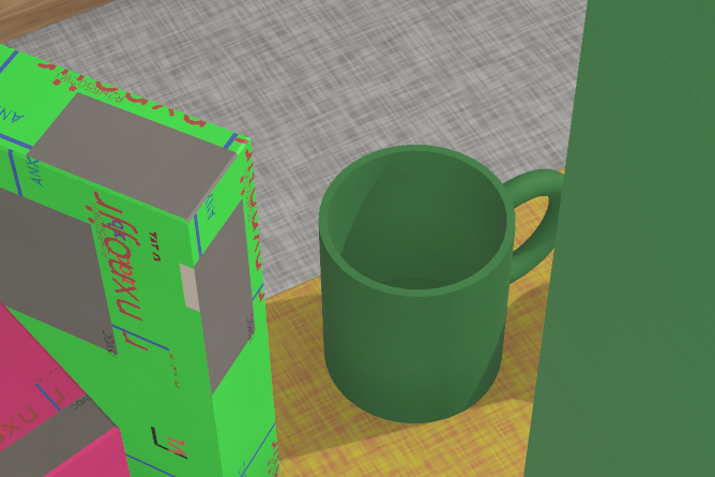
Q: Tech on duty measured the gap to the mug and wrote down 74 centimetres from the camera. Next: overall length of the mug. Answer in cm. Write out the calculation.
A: Depth ≈ 74.0 cm (given)
Endpoints: (397, 422), (452, 150)
Size in the image = √((452 − 397)² + (422 − 150)²) = 278 px
Focal length ≈ 1690 px
True size = depth × size in the image ÷ focal length = 74.0 × 278 ÷ 1690 = 12.2 cm
